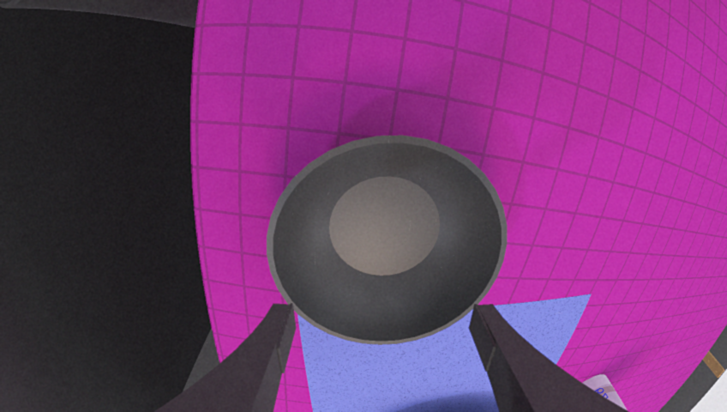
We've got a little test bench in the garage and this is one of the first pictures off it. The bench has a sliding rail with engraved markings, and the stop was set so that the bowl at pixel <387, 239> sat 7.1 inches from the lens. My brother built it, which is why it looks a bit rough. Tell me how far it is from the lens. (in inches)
7.1 inches
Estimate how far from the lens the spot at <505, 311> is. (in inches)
8.3 inches
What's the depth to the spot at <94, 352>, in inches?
14.9 inches
